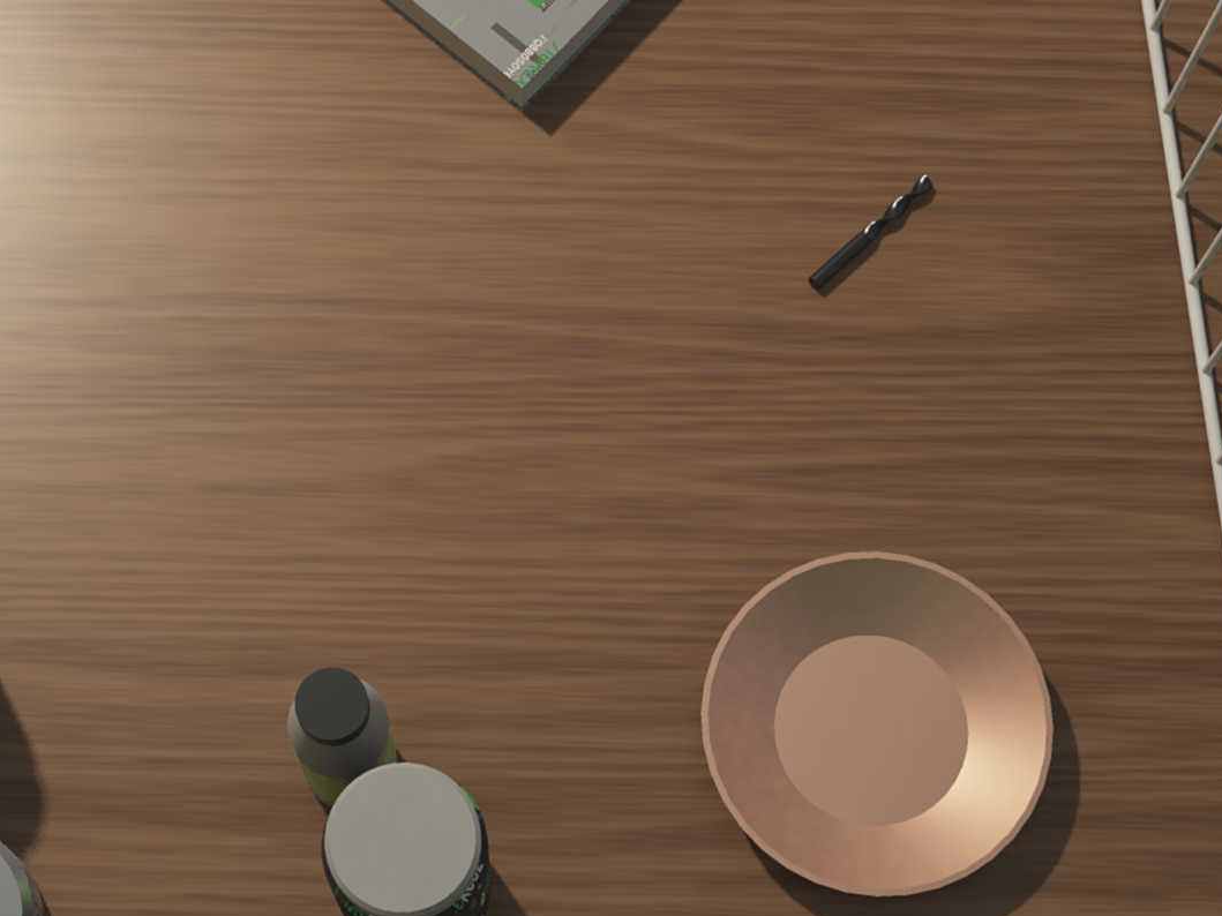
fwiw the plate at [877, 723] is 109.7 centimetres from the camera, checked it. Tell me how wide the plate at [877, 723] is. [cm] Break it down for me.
Depth: about 109.7 cm, as given
Opposite edges: (752, 599), (1001, 848)
Span in pixels = sqrt((1001 - 752)^2 + (848 - 599)^2) = 352 px
Focal length: about 2580 px
Actual span = depth * span in pixels / focal length = 109.7 * 352 / 2580 = 15.0 cm
